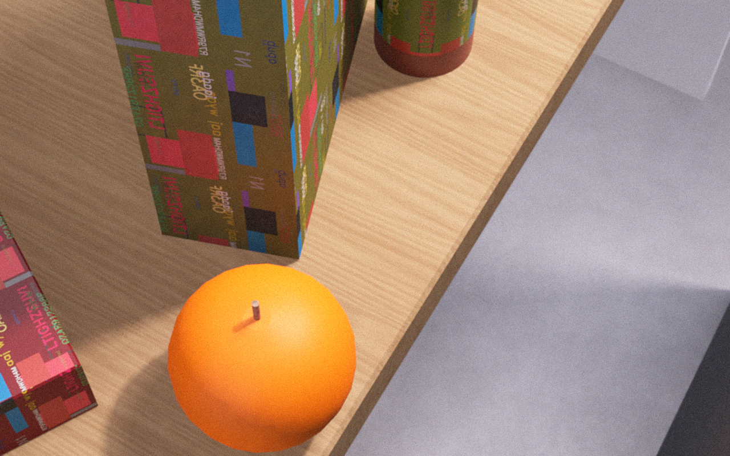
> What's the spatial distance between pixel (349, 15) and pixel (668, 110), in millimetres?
~836 mm
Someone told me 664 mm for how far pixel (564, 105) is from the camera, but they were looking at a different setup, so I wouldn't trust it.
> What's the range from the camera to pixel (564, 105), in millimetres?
~1305 mm
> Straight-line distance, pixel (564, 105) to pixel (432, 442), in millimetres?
~395 mm
